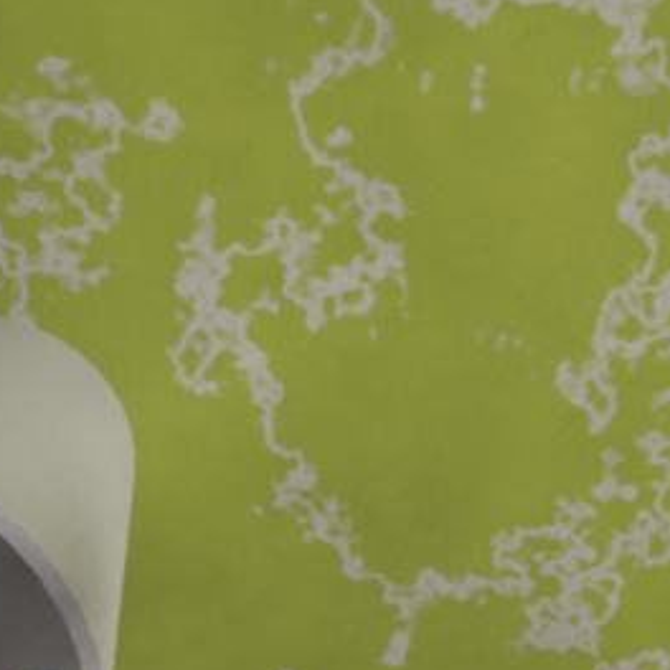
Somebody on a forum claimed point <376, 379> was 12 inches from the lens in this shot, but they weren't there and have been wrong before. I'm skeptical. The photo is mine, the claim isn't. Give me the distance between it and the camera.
It's about 10.2 inches away.
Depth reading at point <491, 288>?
Somewhere near 9.9 inches.
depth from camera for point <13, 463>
That's 7.6 inches.
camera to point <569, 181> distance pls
Close to 9.6 inches.
